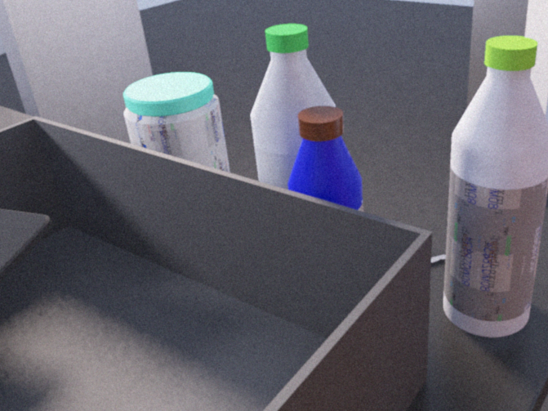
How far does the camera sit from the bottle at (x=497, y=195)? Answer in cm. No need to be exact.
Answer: 37 cm
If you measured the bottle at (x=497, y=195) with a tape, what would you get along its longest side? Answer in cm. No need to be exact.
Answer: 21 cm
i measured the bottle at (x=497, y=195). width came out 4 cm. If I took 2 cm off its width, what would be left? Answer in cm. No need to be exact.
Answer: 2 cm
